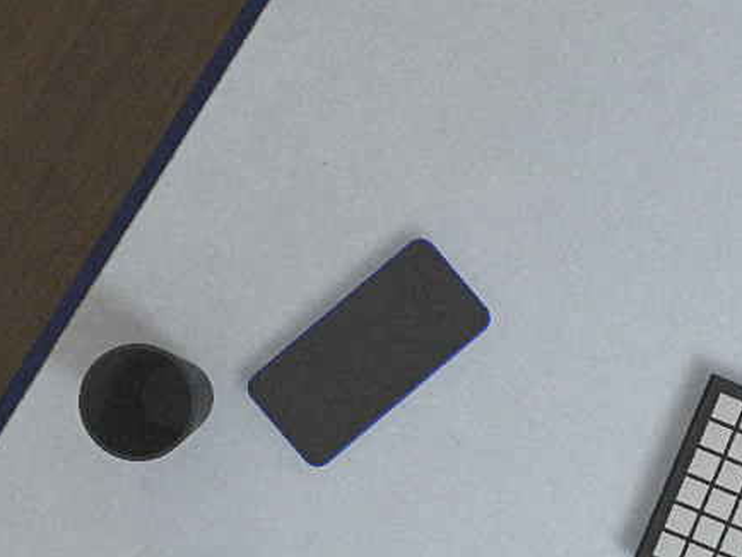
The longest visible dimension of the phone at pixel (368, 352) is 15 cm.
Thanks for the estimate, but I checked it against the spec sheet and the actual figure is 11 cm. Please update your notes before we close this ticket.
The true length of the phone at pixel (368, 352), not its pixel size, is 11 cm.
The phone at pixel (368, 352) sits 84.3 cm from the camera.
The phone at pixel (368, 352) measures 5.3 cm across.
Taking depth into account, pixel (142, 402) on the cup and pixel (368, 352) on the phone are 10.9 cm apart.
